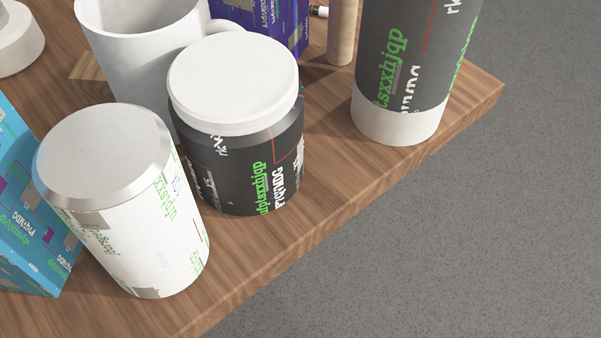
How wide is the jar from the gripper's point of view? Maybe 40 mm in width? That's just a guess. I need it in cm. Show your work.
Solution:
Distance ≈ 28.3 cm
Opposite edges: (174, 128), (303, 119)
Size in pixels = sqrt((303 - 174)^2 + (128 - 119)^2) = 129 px
Focal length ≈ 460 px
Actual size = distance * size in pixels / focal length = 28.3 * 129 / 460 = 7.9 cm
